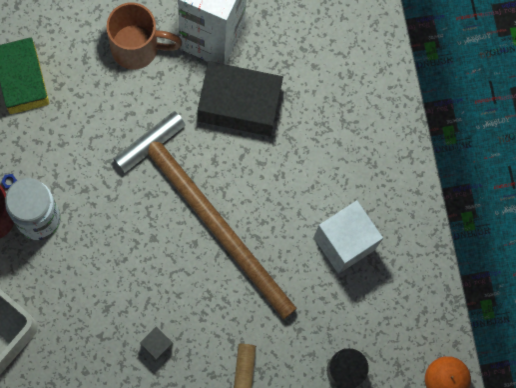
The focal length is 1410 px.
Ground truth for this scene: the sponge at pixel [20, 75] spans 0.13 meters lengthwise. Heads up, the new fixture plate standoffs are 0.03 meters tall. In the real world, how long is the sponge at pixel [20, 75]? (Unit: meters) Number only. 0.13
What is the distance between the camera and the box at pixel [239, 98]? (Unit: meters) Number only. 2.64
